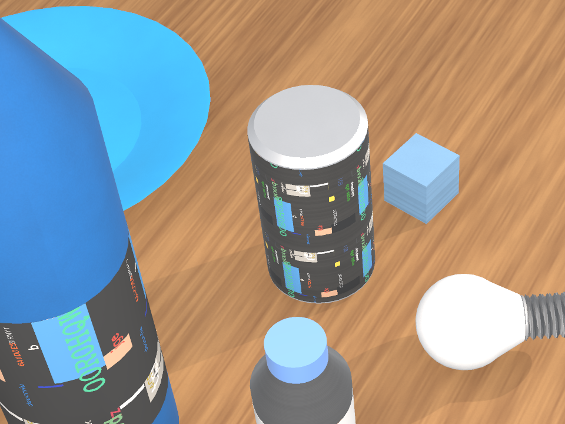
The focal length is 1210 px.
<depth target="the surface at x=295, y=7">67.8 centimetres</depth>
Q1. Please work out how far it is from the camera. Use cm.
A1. 67.8 centimetres

